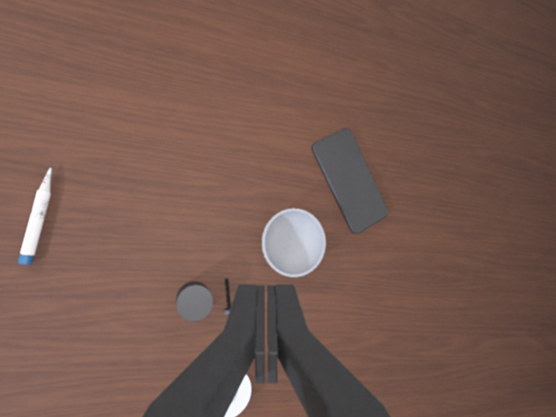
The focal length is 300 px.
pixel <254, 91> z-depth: 433 millimetres
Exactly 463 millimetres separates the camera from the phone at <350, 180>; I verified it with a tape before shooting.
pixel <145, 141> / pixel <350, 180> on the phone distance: 296 millimetres
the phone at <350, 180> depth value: 463 millimetres
